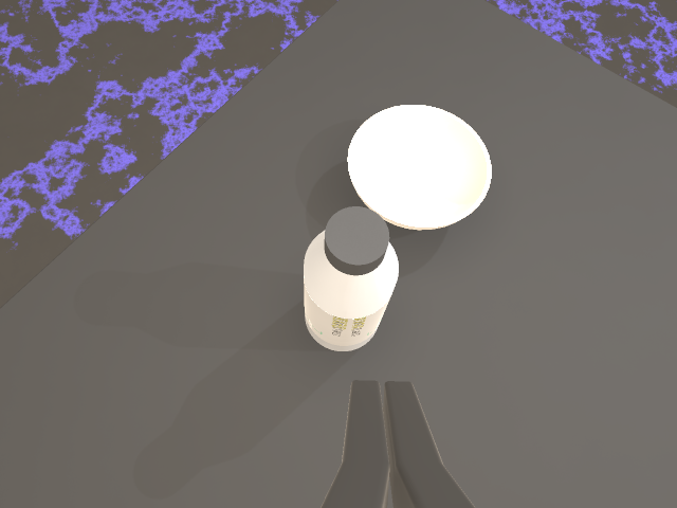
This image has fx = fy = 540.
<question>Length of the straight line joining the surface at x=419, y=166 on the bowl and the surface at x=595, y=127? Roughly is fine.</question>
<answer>6 in</answer>
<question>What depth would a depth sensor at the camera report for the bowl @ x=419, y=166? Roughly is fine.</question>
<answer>16 in</answer>
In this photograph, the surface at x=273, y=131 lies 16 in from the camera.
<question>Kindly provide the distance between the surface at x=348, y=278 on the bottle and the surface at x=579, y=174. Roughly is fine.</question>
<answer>10 in</answer>
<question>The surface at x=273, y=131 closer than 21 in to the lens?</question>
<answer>yep</answer>
